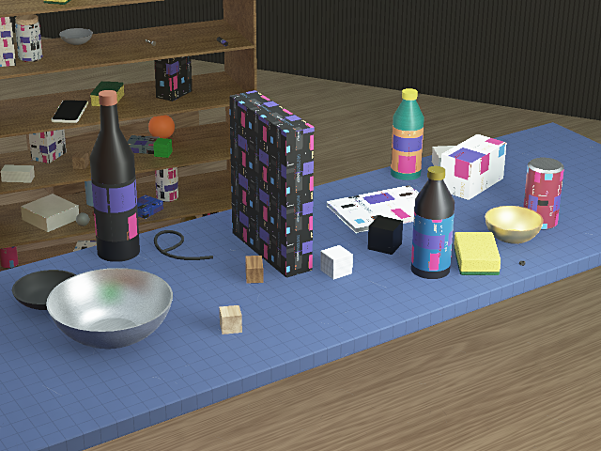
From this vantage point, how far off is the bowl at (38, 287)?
2.03 meters
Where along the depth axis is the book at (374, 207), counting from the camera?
2.3 meters
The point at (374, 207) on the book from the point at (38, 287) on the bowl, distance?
0.66 meters
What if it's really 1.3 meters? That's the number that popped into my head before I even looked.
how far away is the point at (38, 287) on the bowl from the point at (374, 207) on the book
0.66 meters
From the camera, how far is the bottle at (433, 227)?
2.03 meters
